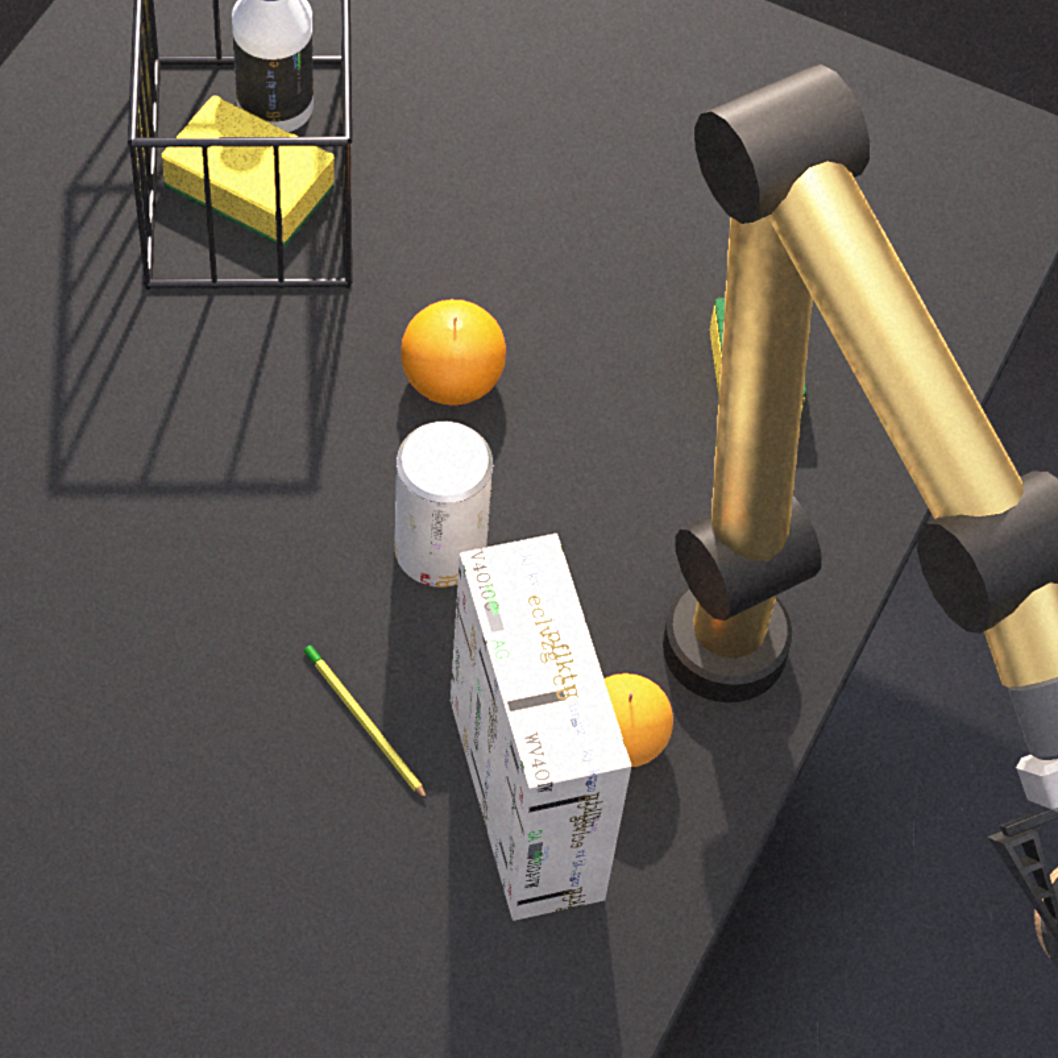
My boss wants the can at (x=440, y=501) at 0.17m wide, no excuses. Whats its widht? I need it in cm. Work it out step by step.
Distance ≈ 182.8 cm
Edges: (395, 502), (490, 506)
Size in pixels = √((490 - 395)² + (506 - 502)²) = 95 px
Focal length ≈ 2660 px
Physical size = distance × size in pixels / focal length = 182.8 × 95 / 2660 = 6.5 cm
